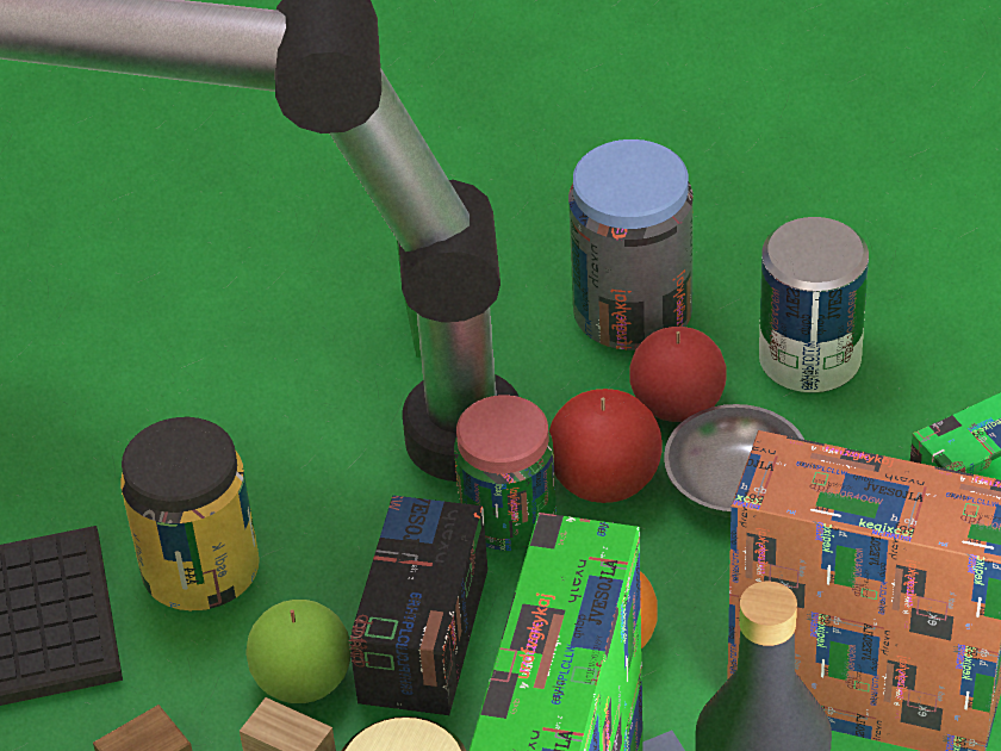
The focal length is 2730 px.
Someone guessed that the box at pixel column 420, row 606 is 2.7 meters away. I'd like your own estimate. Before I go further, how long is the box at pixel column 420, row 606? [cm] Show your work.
Depth ≈ 178.2 cm
Opposite edges: (391, 707), (445, 502)
Size in the image = √((445 - 391)² + (707 - 502)²) = 212 px
Physical size = depth × size in the image / focal length = 178.2 × 212 / 2730 = 13.8 cm
